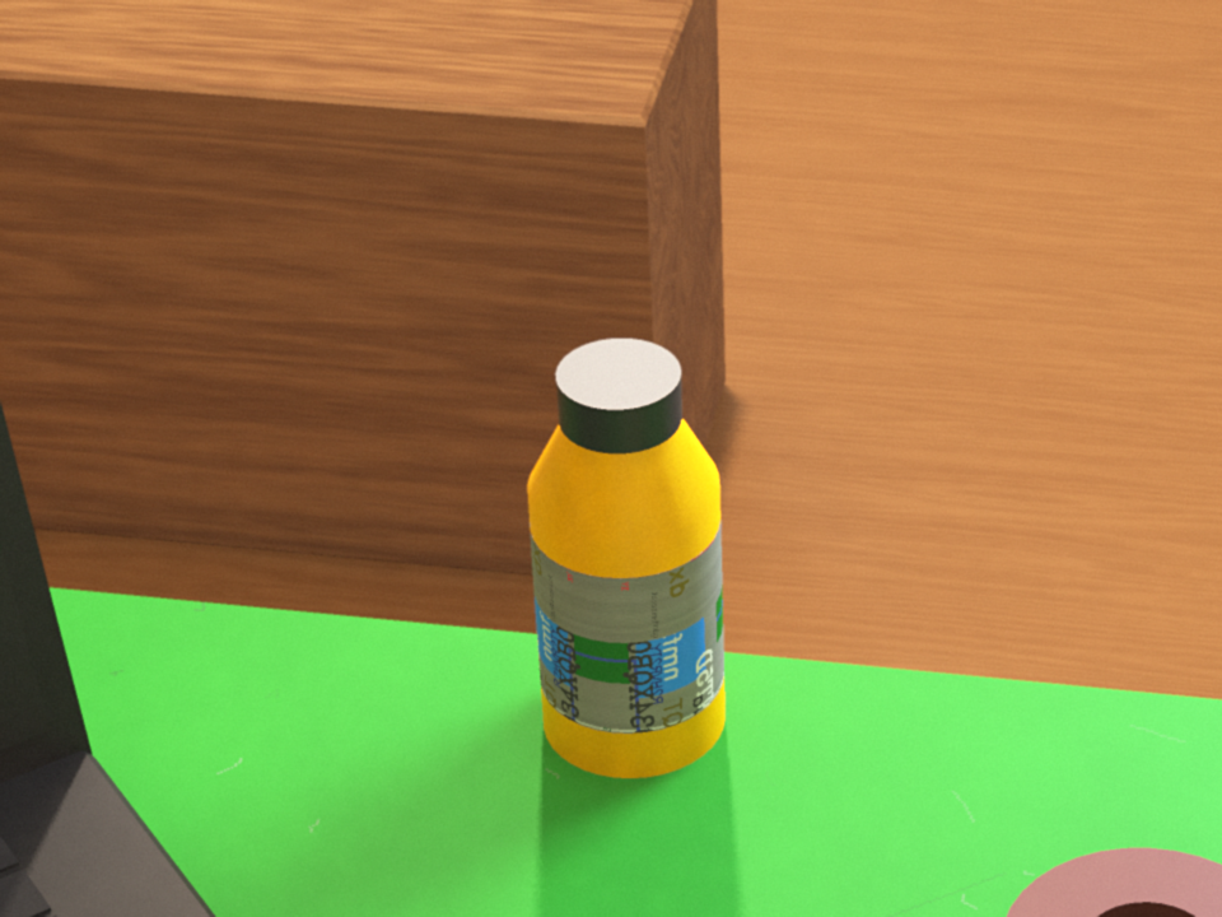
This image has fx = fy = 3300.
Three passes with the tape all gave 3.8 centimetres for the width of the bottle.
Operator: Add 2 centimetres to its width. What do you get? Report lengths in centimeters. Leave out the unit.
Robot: 5.8
